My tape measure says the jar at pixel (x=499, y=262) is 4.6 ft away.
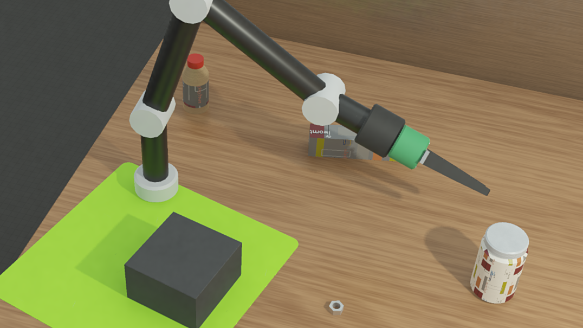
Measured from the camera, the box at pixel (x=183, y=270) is 4.5 ft away.
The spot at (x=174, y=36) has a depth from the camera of 4.5 ft.
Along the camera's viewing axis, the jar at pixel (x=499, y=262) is 4.6 ft out.
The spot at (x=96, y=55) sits 10.2 ft from the camera.
